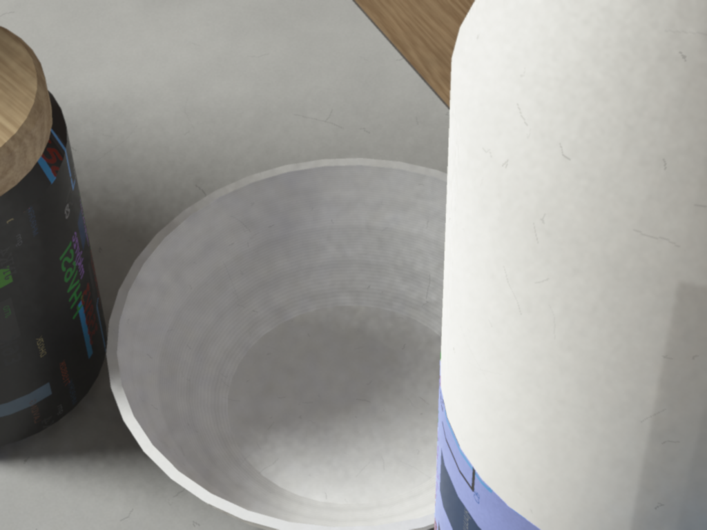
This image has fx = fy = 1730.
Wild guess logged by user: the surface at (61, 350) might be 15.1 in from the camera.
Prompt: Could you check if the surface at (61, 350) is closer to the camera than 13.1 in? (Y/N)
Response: N

